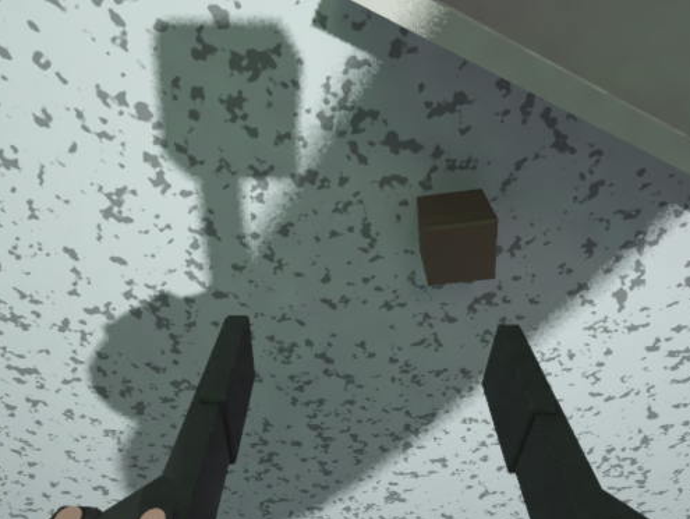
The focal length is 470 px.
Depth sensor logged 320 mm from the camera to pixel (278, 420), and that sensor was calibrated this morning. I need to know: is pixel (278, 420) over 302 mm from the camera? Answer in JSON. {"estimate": true}
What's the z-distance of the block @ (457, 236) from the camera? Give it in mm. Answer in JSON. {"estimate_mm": 200}
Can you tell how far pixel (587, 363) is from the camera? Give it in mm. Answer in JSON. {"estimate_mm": 288}
